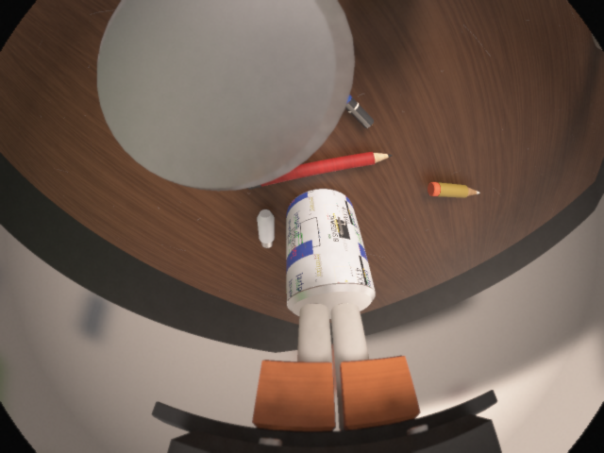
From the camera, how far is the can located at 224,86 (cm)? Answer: 2.8
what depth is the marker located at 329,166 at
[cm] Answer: 18.3
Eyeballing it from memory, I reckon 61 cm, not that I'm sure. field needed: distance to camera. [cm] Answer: 18.3
